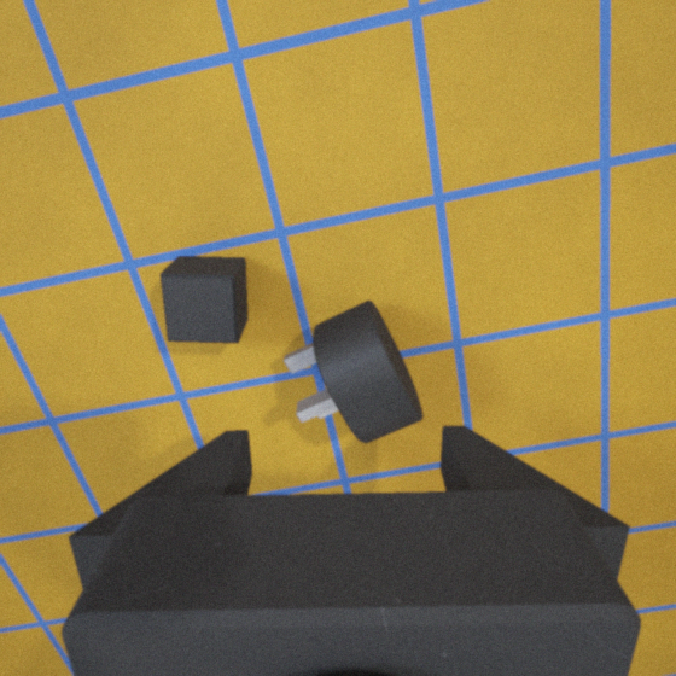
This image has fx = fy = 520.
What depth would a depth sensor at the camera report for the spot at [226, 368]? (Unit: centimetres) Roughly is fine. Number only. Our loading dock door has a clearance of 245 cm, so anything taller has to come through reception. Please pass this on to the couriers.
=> 21
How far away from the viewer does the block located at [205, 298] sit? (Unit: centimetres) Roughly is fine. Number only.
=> 17
